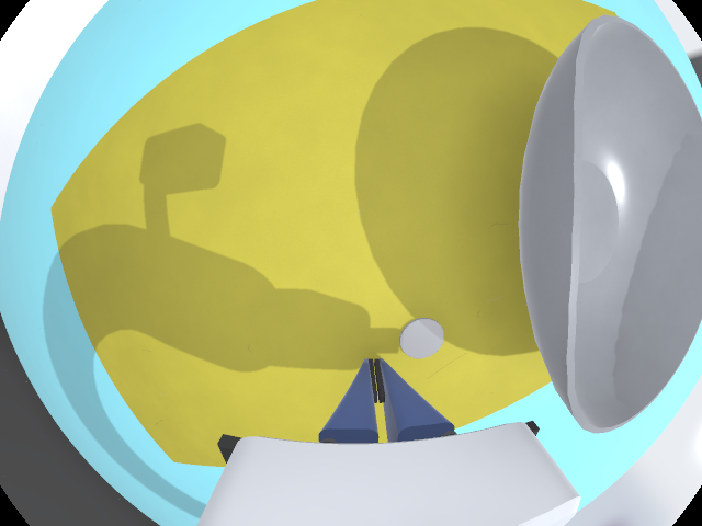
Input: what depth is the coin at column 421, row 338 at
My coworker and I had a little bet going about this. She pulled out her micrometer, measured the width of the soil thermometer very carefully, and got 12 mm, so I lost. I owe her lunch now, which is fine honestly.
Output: about 126 mm
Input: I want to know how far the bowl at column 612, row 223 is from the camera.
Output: about 107 mm
